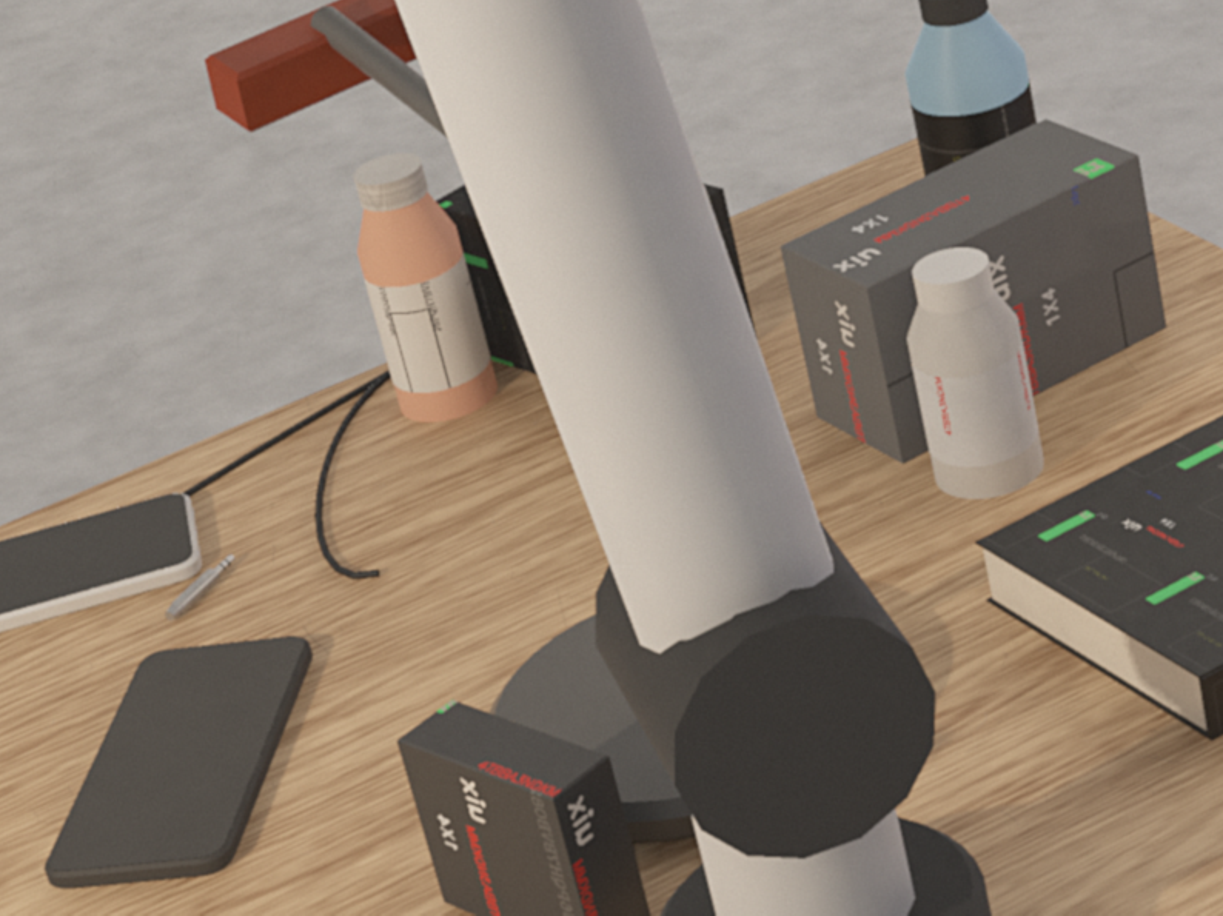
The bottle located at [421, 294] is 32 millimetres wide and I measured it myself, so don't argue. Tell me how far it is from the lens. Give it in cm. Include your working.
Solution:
Physical size = 3.2 cm (from the question)
Edge pixels: (370, 300), (466, 274)
Size in the image = √((466 - 370)² + (300 - 274)²) = 99 px
Focal length ≈ 3550 px
Depth = focal length · physical size / size in the image = 3550 · 3.2 / 99 = 114.7 cm
